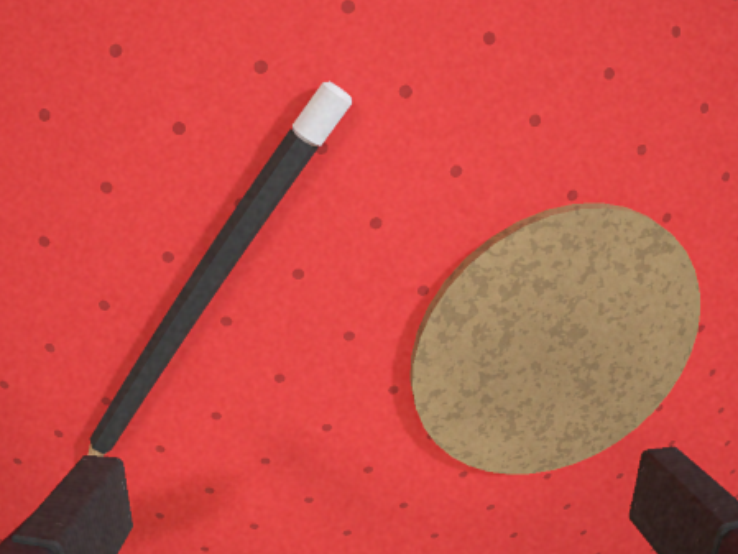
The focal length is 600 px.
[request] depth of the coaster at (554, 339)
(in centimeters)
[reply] 17.5 cm.
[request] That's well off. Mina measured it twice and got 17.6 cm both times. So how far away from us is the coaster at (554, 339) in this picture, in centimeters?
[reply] 17.6 cm.
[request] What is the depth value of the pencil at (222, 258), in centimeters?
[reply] 14.6 cm.
